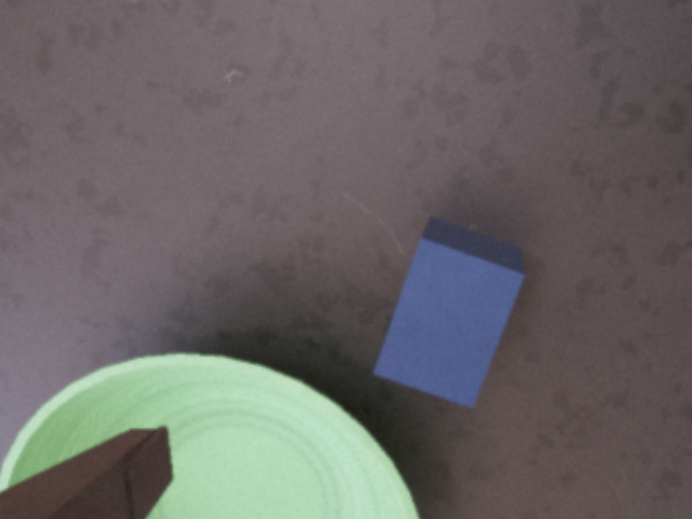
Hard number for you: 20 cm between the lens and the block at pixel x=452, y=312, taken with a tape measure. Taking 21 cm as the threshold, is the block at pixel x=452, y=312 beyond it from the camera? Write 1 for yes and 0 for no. 0
